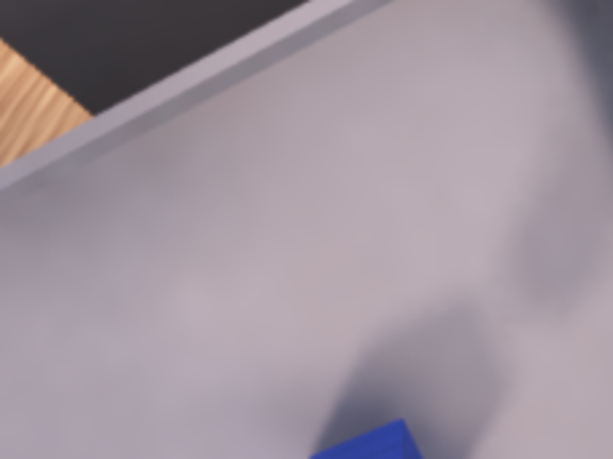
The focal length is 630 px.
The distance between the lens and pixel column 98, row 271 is 0.2 m.
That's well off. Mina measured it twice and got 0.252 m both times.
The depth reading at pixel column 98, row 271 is 0.252 m.
